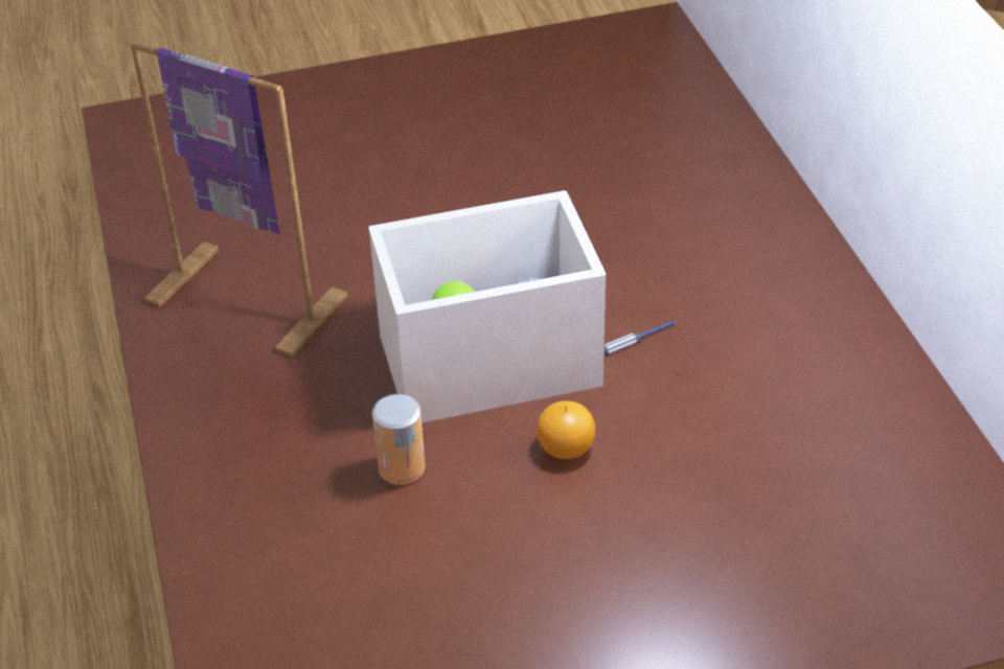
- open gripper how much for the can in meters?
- The physical width of the can comes out to 0.06m.
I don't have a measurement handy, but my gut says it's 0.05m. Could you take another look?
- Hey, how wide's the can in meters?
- Measured across, the can comes to 0.06m.
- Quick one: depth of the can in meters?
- Relative to the camera, the can sits at a depth of 2.23m.
